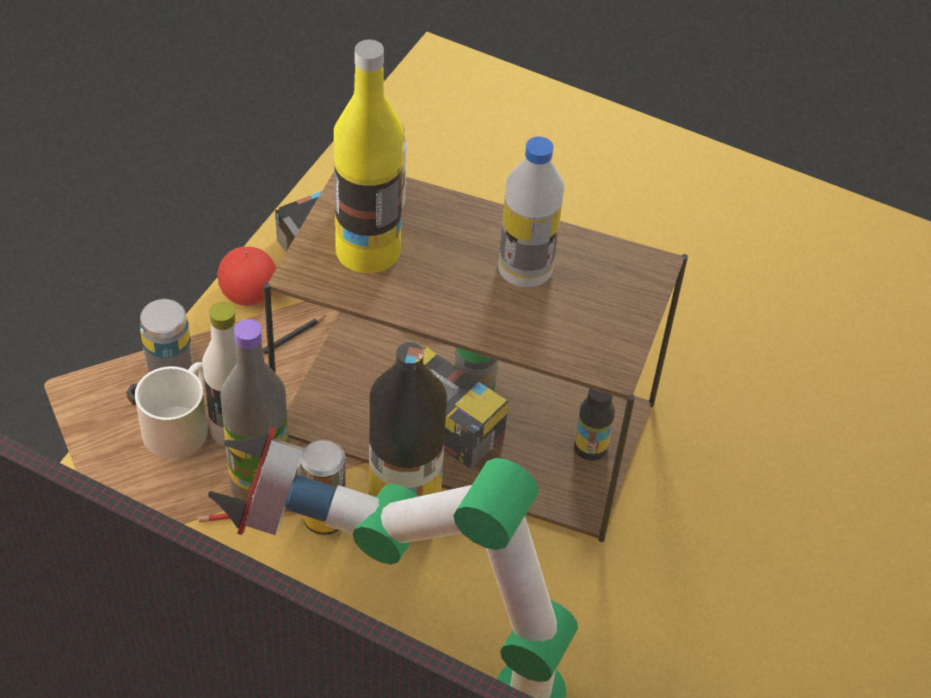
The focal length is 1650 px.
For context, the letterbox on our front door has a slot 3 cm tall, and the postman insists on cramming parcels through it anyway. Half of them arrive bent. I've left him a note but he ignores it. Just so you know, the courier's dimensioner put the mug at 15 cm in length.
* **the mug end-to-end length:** 15 cm.
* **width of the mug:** 10 cm.
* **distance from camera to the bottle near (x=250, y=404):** 244 cm.
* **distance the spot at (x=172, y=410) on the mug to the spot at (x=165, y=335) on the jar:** 13 cm.
